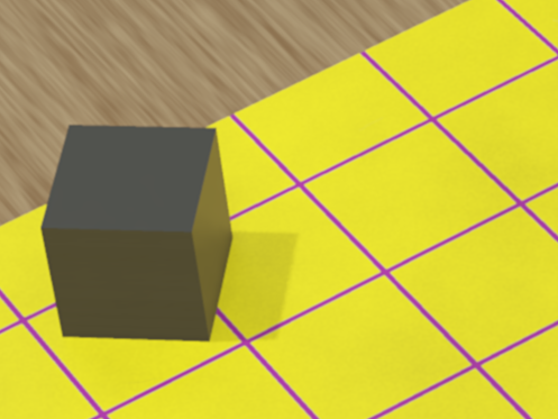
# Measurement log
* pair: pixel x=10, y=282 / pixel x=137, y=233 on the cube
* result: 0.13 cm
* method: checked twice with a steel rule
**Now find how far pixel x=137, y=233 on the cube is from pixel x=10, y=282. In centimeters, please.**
It looks closer to 4.7 cm, so I'd double-check that 0.13 cm.

